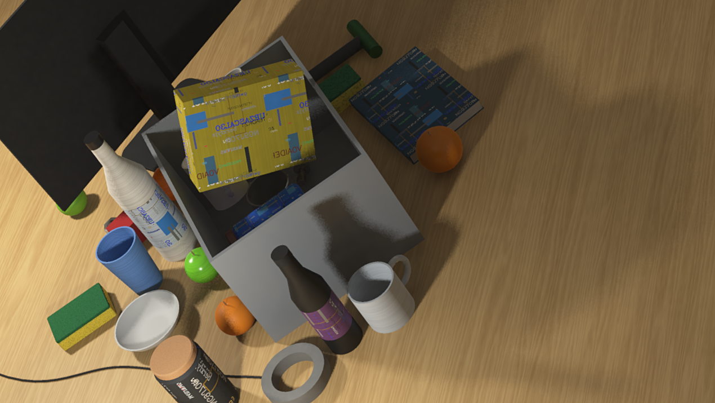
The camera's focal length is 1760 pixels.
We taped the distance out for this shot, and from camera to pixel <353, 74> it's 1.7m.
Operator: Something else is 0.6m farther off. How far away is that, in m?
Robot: 2.3m
